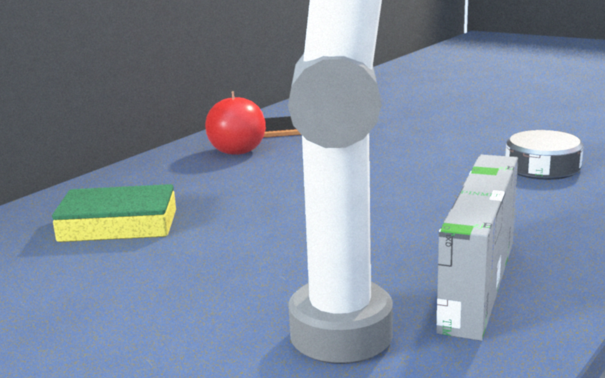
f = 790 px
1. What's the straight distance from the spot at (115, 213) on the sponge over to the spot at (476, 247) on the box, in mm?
380
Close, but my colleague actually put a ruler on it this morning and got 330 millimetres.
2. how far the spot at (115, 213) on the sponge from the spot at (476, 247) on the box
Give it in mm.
330
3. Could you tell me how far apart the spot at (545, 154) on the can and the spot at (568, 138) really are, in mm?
50
